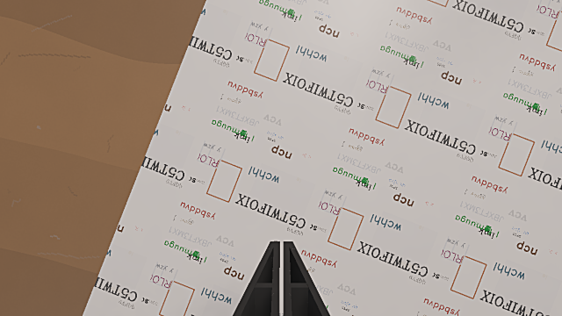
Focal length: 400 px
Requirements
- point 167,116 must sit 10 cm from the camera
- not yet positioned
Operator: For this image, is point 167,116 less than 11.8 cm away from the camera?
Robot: No.
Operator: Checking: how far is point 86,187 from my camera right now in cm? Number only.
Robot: 18.2
